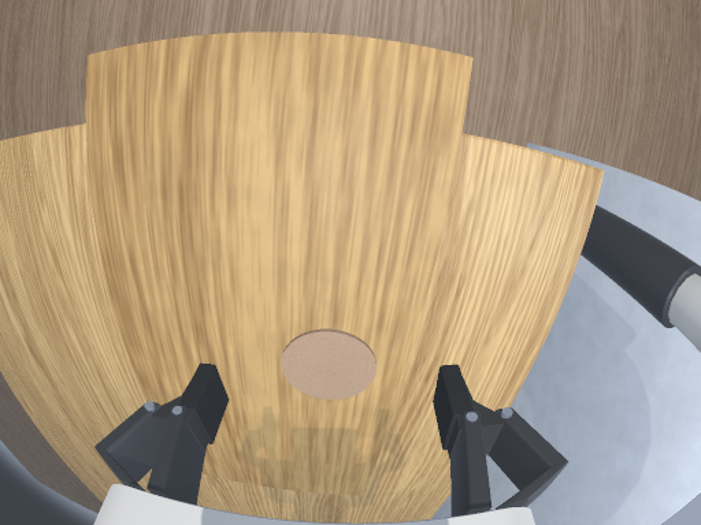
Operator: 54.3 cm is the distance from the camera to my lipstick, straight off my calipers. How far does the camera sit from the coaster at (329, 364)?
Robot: ~29.7 cm.
